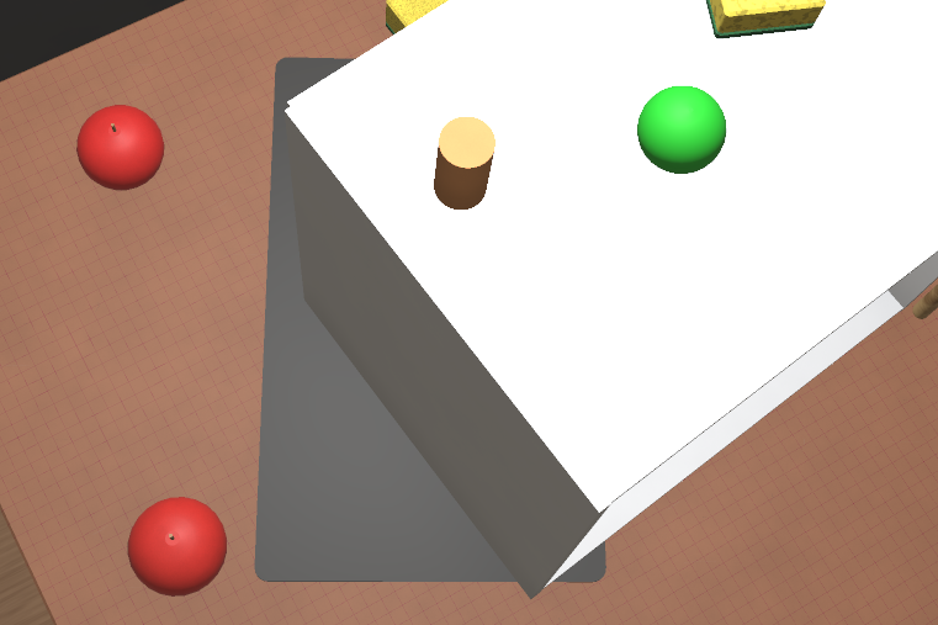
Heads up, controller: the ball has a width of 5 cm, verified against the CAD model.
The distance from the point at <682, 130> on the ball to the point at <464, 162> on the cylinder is 13 cm.
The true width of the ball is 5 cm.
